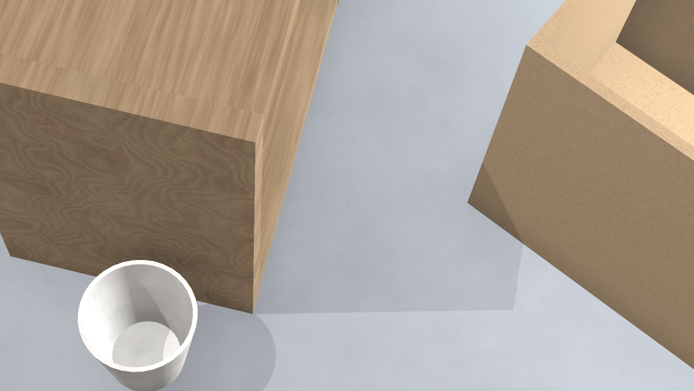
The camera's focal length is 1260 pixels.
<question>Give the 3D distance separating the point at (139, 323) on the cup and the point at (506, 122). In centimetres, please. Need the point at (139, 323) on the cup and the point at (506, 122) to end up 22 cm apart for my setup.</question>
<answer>Roughly 29 cm.</answer>
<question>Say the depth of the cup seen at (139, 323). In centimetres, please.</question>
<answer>Roughly 87.9 cm.</answer>
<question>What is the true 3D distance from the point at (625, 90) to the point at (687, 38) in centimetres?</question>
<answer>Roughly 6.6 cm.</answer>
